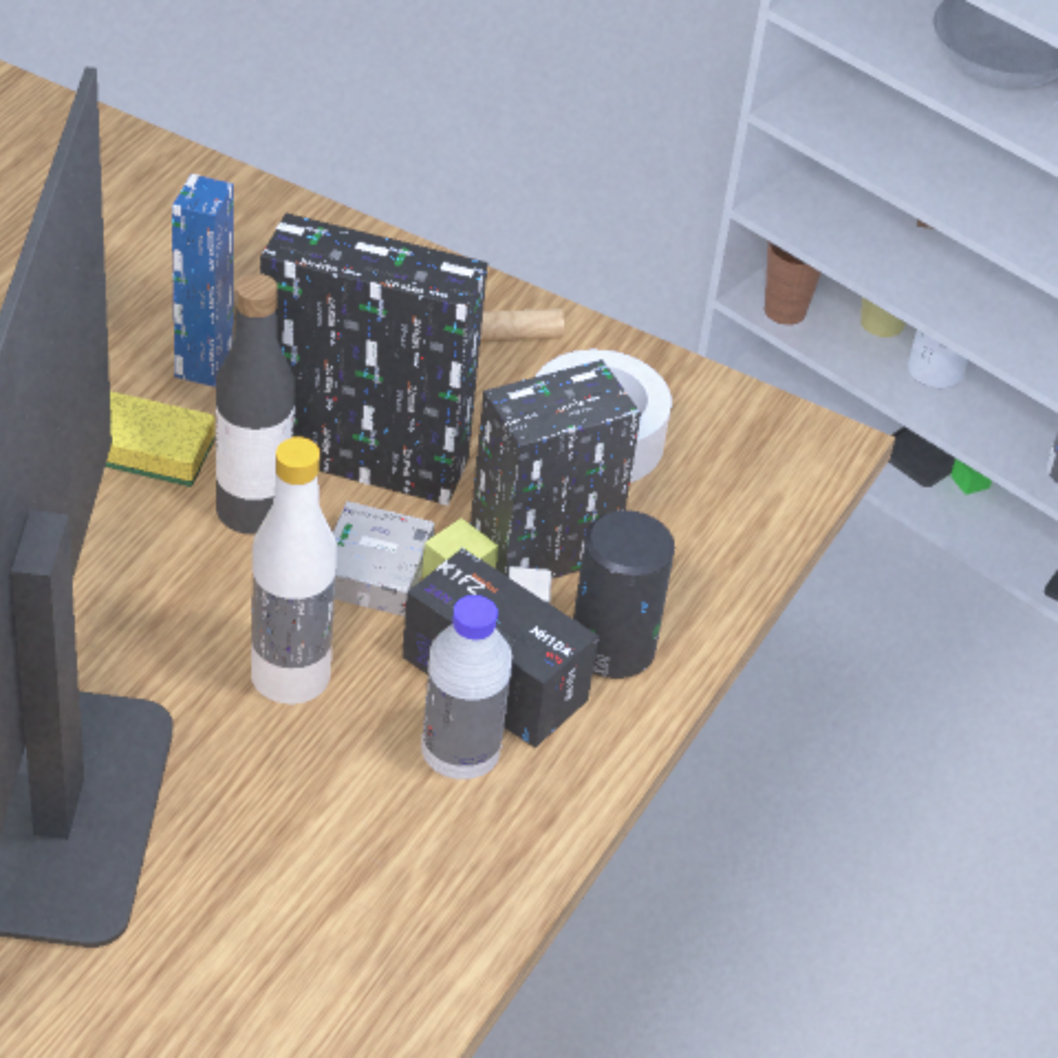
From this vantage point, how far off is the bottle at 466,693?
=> The range from the camera to the bottle at 466,693 is 1.79 metres.
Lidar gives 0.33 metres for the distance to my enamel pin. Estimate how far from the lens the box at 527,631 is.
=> The range from the camera to the box at 527,631 is 1.86 metres.
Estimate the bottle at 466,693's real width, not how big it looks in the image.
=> The bottle at 466,693 measures 0.06 metres across.
